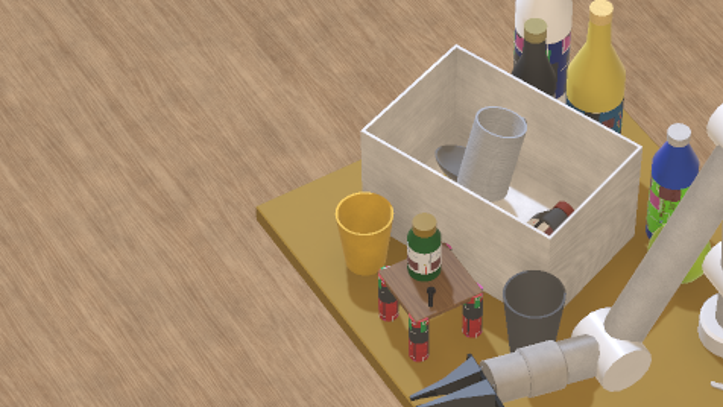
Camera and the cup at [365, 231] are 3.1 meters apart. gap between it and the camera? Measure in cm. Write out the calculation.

Distance from the camera = 310.0 cm (your figure)
There's nothing to calculate: the depth is 310.0 cm.
